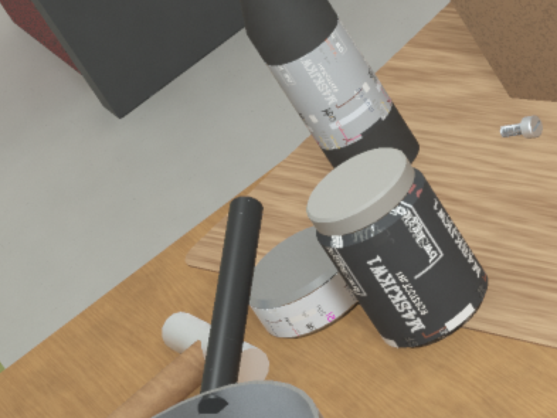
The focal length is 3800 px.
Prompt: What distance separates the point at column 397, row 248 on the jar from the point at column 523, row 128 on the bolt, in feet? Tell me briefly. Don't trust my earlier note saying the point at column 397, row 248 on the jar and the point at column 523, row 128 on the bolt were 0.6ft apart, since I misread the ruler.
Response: About 0.7ft, straight-line.

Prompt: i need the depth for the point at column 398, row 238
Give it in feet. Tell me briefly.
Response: 7.8ft, roughly.

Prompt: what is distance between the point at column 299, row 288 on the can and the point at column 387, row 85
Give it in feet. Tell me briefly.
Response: Looks like 1ft.

